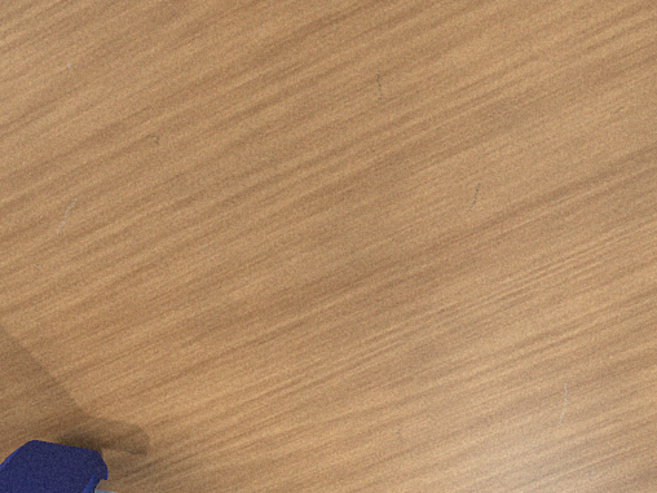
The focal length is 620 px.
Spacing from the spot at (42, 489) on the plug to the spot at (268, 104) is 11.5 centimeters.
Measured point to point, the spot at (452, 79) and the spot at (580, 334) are 8.1 centimeters apart.
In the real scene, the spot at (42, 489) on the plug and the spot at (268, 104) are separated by 11.5 centimeters, point to point.
